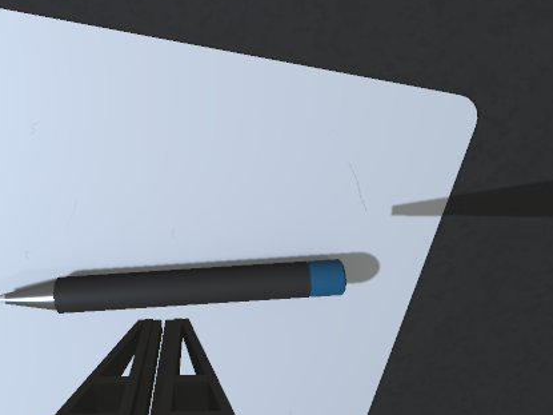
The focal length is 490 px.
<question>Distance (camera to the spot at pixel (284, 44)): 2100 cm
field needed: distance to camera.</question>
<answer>About 17.3 cm, going by the photo. Is 2100 cm a typo?</answer>
